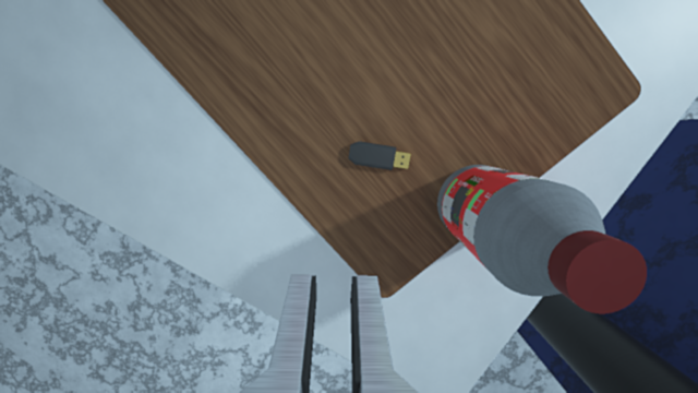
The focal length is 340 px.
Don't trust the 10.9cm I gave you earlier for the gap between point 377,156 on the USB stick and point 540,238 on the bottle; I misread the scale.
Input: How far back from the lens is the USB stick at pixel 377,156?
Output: 26.3cm
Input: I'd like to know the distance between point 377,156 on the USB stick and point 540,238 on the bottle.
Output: 13.8cm
